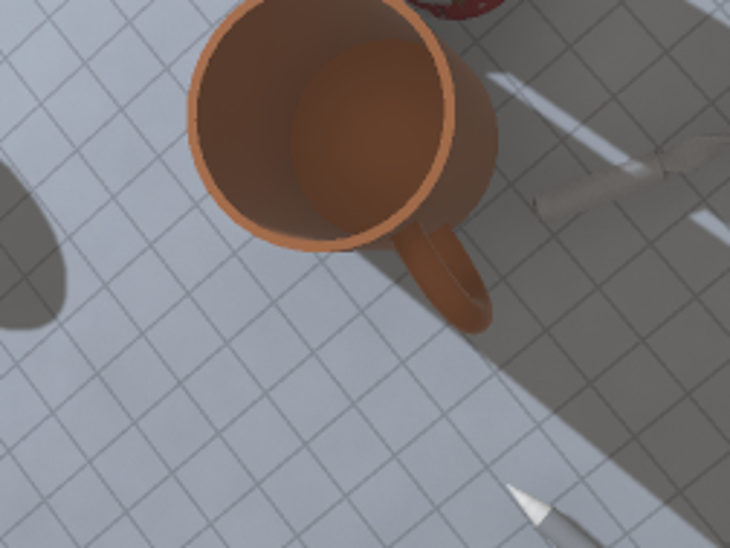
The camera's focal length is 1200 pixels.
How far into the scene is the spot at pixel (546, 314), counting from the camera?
417mm
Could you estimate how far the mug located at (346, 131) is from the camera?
428mm
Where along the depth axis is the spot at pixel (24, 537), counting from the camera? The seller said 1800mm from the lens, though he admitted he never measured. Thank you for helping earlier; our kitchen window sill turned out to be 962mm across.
465mm
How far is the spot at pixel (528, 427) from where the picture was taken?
419mm
